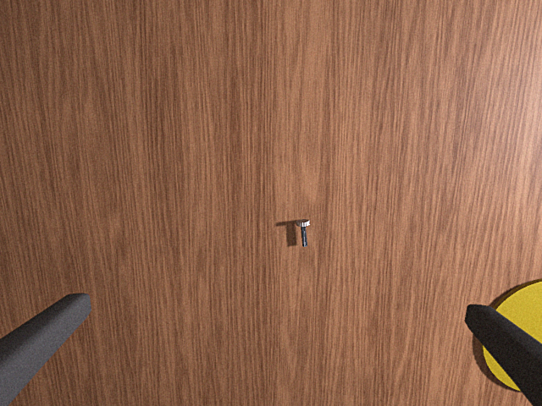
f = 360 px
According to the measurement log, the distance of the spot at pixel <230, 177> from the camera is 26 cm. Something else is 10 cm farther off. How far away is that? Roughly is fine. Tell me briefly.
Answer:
That comes to 36 cm.
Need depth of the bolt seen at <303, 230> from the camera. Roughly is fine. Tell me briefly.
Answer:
The depth is 26 cm.
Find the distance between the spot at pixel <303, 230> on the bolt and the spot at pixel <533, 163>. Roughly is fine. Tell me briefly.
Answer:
17 cm
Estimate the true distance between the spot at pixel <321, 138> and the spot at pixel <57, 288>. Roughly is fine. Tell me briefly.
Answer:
I get 24 cm.
